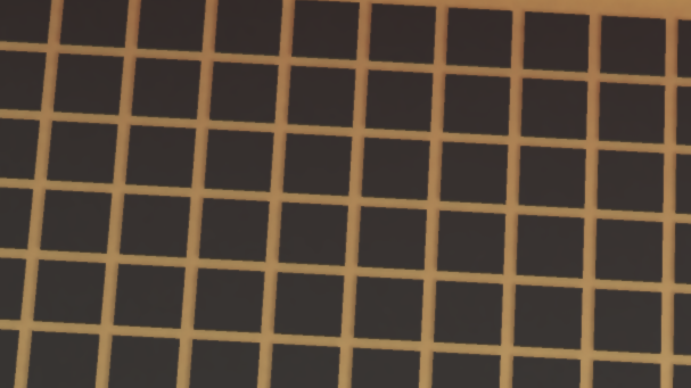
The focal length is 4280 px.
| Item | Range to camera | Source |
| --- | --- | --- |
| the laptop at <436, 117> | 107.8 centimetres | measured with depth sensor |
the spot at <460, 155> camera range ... 107.2 centimetres
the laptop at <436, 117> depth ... 107.8 centimetres
